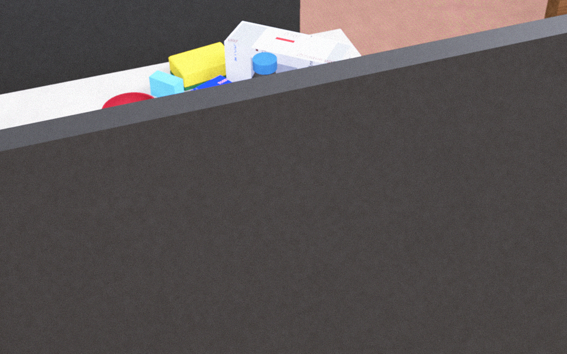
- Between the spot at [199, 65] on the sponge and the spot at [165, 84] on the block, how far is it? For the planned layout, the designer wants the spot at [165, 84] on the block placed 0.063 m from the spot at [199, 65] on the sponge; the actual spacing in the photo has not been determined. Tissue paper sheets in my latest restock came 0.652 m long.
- 0.069 m
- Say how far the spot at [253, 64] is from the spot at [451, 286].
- 0.465 m
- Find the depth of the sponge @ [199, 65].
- 1.372 m
